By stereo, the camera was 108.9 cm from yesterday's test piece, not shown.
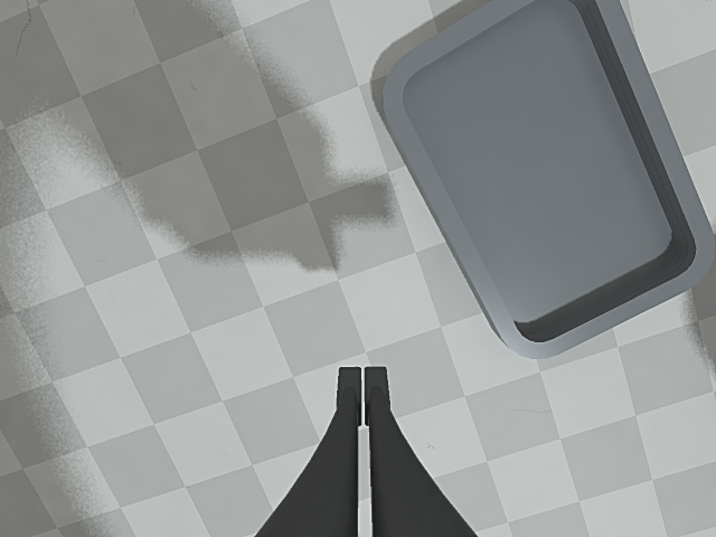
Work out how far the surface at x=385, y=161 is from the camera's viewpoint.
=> I'd estimate 15.8 cm.
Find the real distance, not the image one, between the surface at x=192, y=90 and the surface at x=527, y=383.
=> 19.9 cm or so.
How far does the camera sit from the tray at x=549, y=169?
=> It's about 15.4 cm away.
